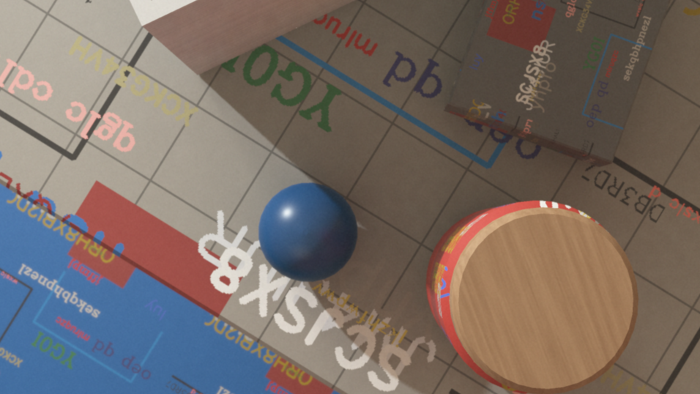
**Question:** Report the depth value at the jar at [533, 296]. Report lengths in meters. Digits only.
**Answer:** 0.367

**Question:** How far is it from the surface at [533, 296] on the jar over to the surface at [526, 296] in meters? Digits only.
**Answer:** 0.002

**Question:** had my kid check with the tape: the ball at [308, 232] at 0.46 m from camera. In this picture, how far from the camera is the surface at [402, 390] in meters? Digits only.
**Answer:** 0.497

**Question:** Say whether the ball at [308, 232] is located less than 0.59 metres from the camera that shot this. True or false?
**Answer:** True.

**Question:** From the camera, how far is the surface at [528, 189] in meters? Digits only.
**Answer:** 0.498

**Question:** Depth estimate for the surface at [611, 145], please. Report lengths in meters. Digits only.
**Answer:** 0.469

